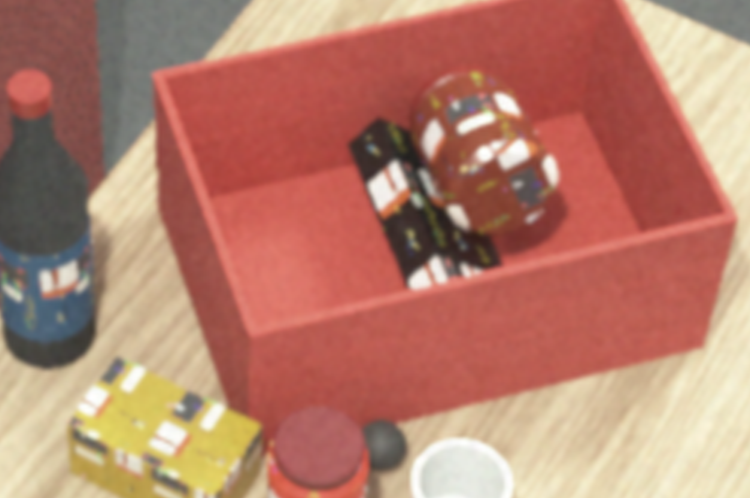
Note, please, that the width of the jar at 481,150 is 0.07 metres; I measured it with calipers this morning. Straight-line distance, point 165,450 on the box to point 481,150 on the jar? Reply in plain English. Straight line: 0.28 metres.
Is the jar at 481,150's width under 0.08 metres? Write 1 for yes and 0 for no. 1
